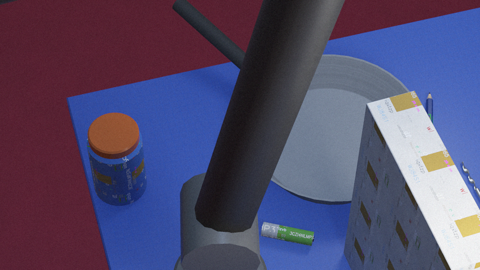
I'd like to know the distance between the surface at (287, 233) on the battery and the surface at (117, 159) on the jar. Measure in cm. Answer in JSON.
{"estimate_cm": 23}
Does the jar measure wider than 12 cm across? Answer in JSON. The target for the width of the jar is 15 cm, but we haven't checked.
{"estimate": false}
